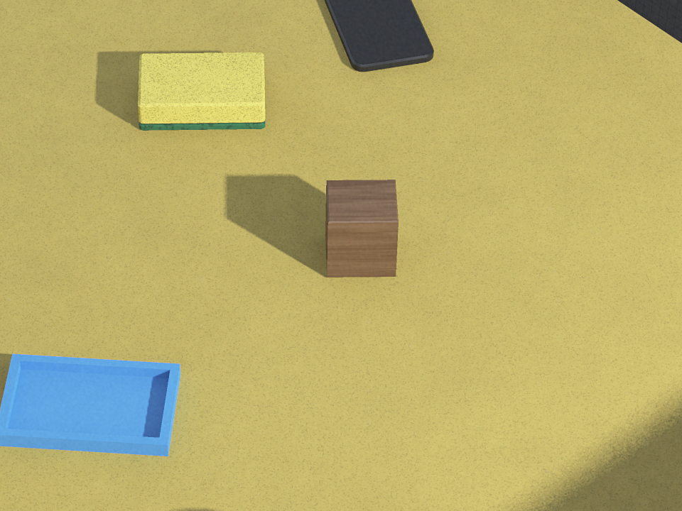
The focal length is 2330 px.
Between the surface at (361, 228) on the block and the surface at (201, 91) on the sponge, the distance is 0.22 m.
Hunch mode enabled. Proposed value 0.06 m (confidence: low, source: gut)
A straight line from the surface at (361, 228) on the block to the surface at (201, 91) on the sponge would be 0.22 m long.
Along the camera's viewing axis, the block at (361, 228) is 1.67 m out.
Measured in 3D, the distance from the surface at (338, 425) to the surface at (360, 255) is 0.15 m.
